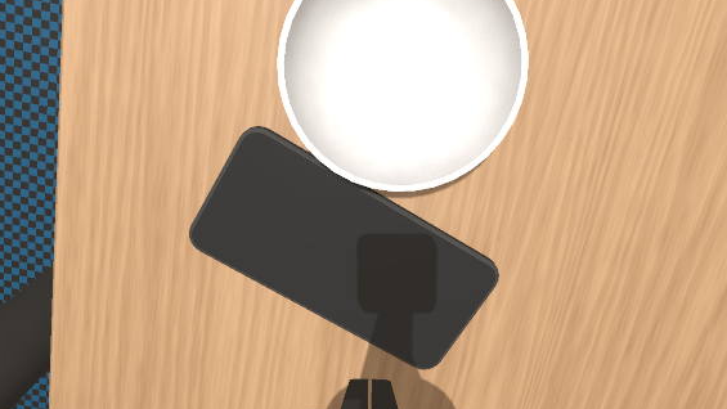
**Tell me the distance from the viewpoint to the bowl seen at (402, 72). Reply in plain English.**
11.3 in.

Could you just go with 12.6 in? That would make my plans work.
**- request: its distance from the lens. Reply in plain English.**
About 11.3 in.

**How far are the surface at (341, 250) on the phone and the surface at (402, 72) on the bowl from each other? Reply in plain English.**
That's roughly 3.8 in.

